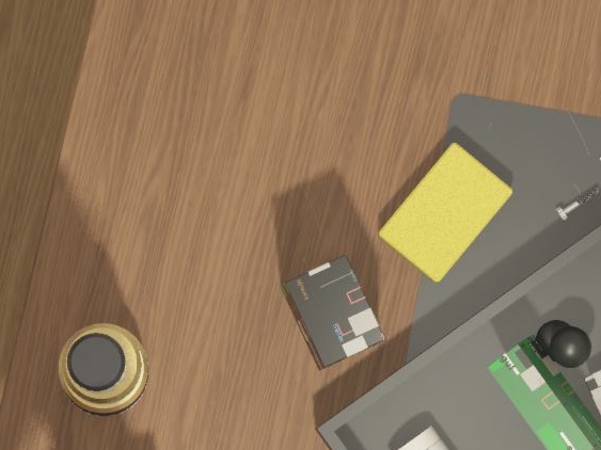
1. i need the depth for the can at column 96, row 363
about 4.74 m
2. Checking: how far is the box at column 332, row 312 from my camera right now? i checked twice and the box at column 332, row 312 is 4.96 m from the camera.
4.96 m
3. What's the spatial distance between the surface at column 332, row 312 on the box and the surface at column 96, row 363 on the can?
about 0.27 m
